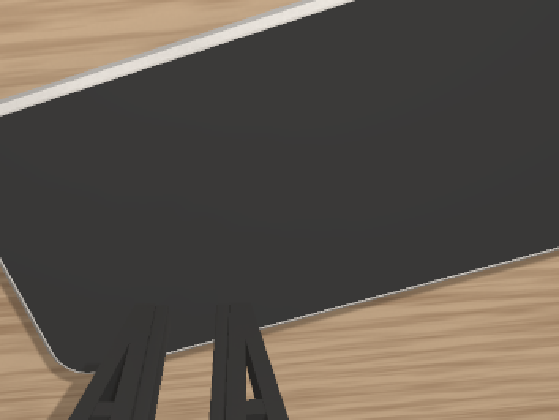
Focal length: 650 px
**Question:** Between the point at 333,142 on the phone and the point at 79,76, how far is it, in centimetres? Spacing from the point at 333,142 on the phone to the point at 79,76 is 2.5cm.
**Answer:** I'll go with the given 2.5cm.

